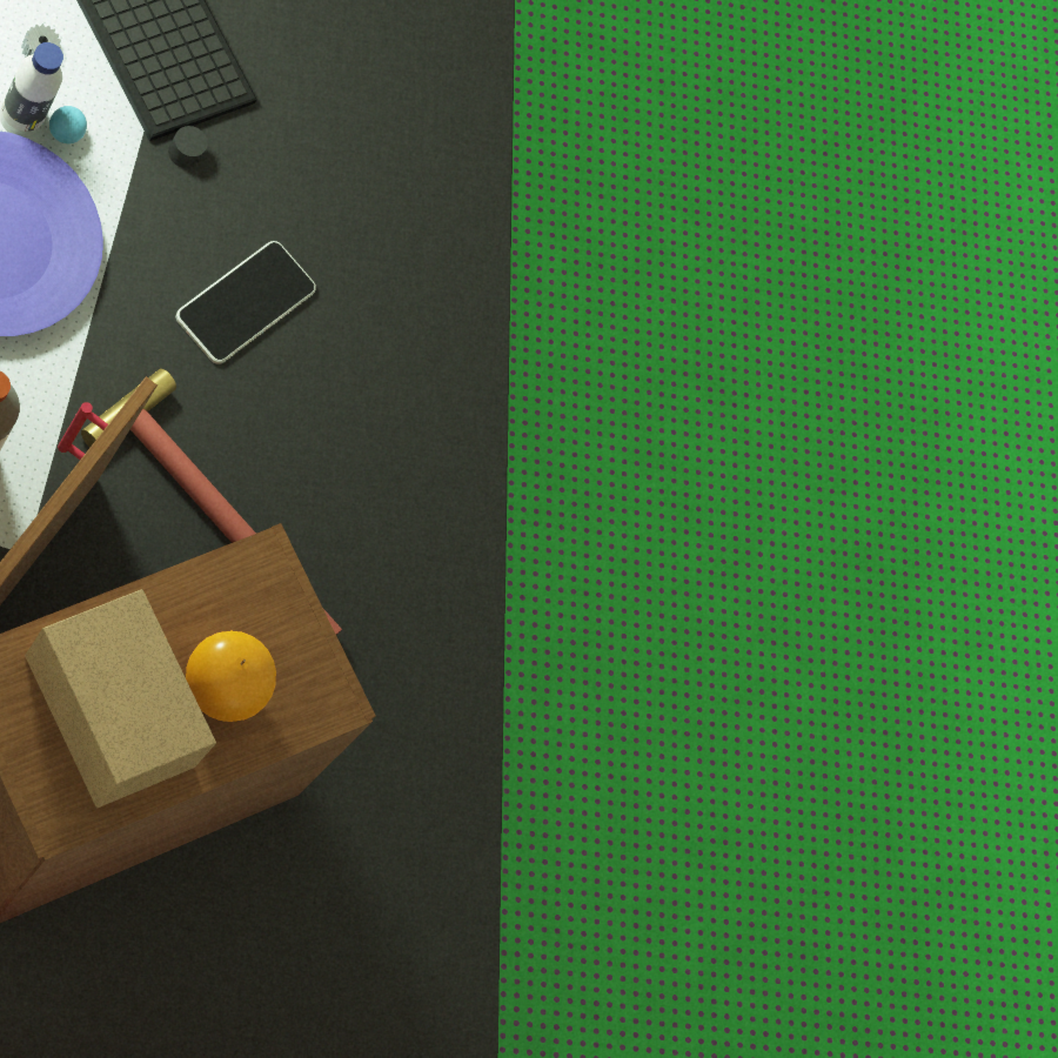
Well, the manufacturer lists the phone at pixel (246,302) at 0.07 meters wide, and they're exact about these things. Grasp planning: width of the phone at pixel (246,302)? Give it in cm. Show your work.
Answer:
Real size = 7.0 cm (as stated)
Answer: 7.0 cm
